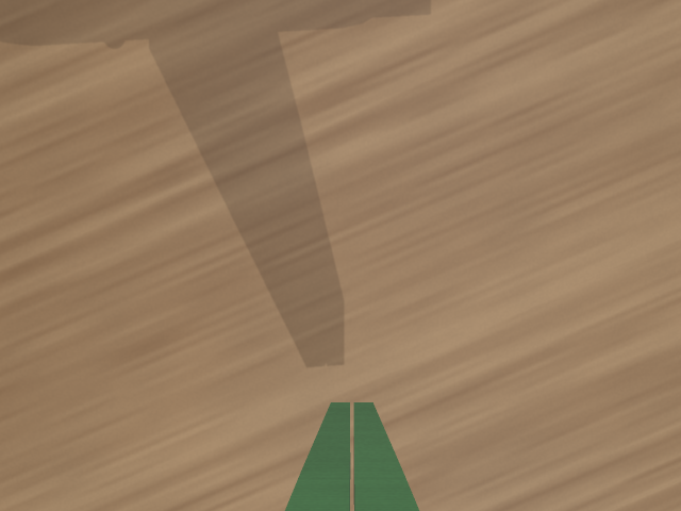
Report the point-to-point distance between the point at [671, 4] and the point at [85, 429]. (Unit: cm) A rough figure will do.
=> Just about 18 centimeters.
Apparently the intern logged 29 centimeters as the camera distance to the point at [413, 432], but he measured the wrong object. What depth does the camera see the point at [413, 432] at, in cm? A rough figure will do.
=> Depth: 17 centimeters.
